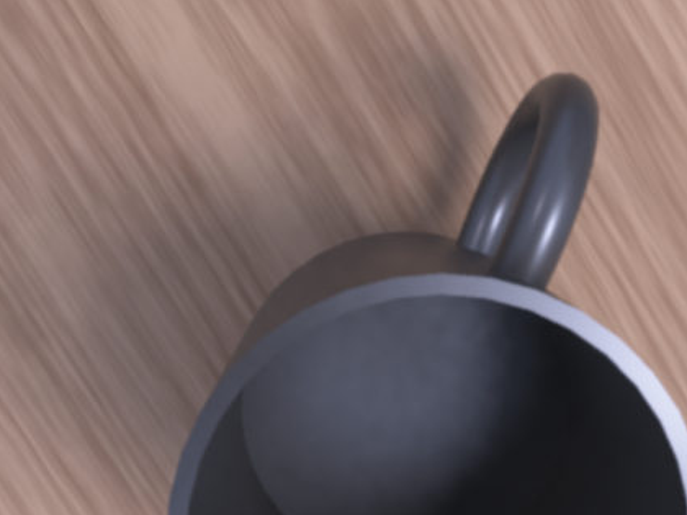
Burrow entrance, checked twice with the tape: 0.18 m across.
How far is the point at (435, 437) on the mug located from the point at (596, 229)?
From the point at (435, 437) on the mug to the point at (596, 229) it is 0.06 m.

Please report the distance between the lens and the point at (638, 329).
Measured from the camera, the point at (638, 329) is 0.23 m away.

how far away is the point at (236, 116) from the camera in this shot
Seen from the camera, the point at (236, 116) lies at a depth of 0.23 m.

